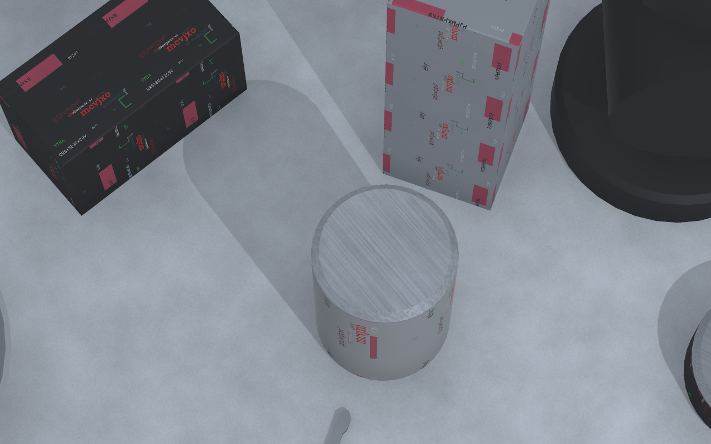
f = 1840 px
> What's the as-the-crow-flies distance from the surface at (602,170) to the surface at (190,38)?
approx 23.8cm
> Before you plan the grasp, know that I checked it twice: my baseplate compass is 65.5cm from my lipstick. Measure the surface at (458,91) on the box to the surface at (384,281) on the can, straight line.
Looks like 10.2cm.
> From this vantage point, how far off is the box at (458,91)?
It's about 91.8cm away.
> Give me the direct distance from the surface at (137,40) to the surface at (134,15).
roughly 1.5cm
